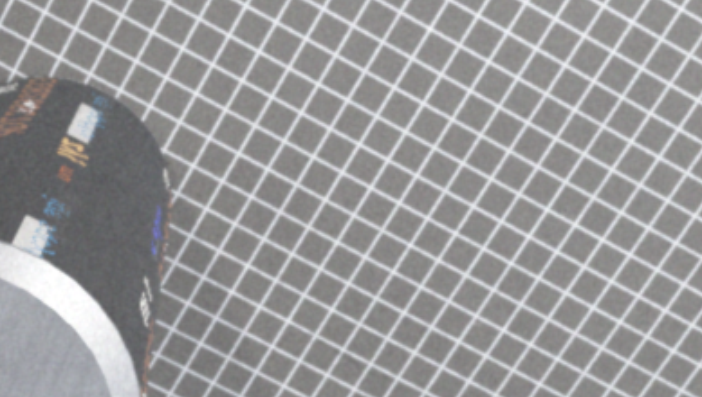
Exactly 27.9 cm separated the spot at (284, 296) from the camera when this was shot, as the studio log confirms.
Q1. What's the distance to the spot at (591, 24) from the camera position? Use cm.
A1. Depth: 26.5 centimeters.

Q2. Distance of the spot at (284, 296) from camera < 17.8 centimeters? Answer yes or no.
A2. no

